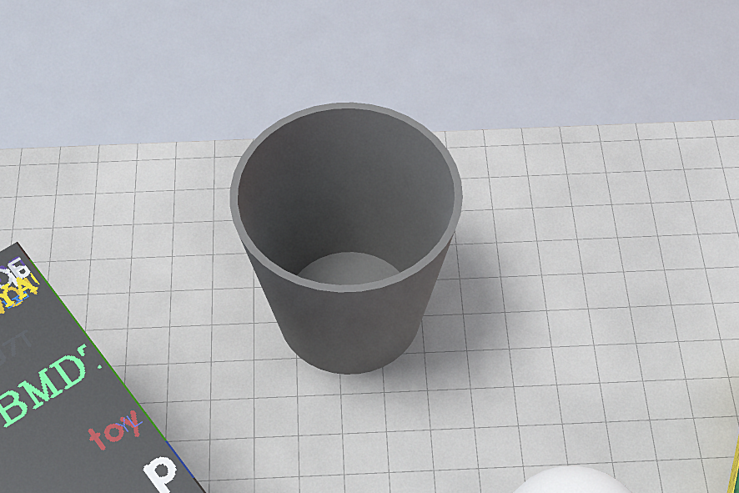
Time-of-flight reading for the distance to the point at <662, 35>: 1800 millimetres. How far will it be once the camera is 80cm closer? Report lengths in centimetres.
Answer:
100cm
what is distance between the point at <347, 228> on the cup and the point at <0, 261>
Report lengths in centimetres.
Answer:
16.4cm
